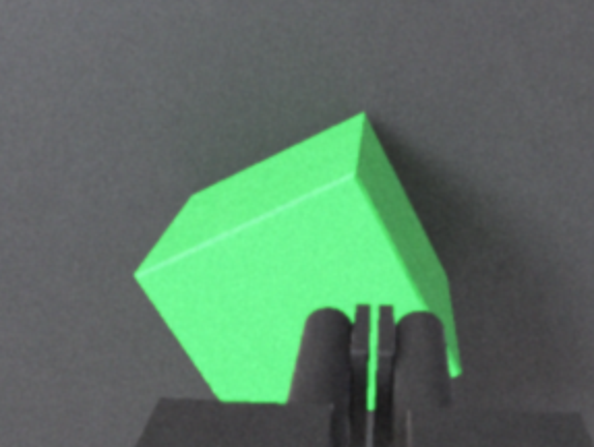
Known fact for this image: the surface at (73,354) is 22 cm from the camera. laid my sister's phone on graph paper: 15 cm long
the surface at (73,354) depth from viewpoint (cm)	22
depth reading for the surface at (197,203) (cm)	18
